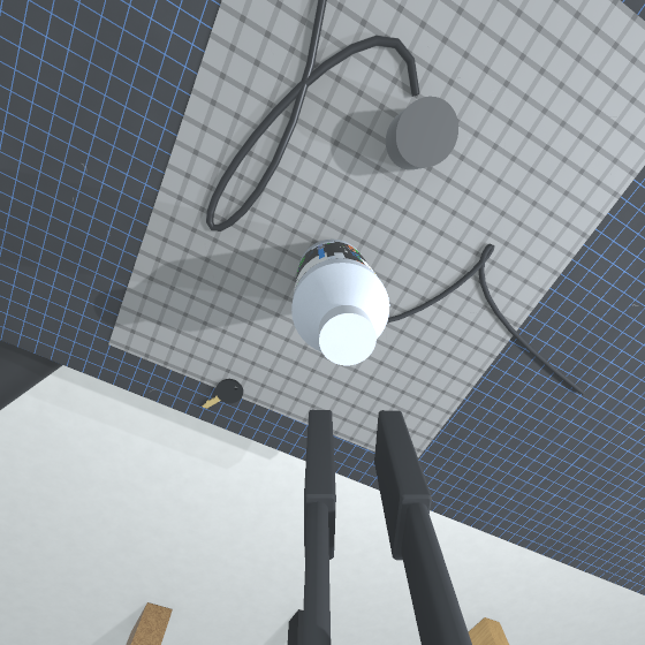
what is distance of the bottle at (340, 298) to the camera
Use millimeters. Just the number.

193

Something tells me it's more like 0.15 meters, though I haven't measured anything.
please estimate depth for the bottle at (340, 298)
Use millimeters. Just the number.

193

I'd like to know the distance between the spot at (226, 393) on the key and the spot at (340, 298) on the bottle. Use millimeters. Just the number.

214

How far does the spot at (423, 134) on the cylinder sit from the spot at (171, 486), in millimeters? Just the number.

1795

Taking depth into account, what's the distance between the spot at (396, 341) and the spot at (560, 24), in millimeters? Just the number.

273

